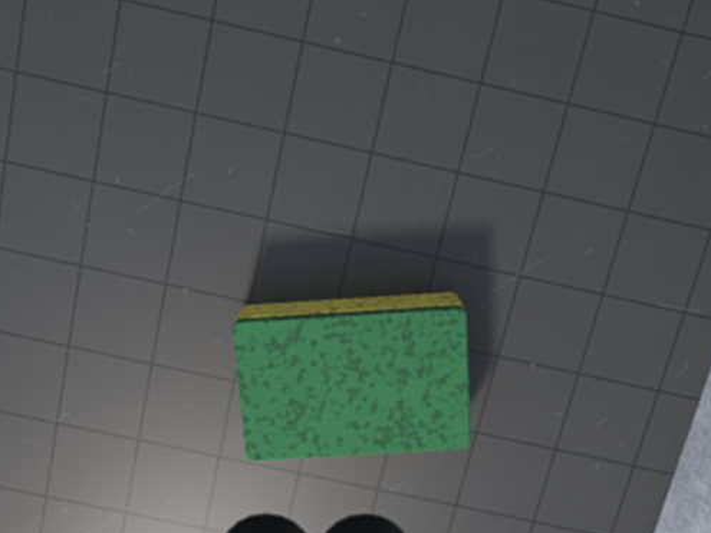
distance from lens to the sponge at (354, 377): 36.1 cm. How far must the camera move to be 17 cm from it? 19.1 cm
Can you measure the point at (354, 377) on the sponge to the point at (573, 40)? 19.5 cm
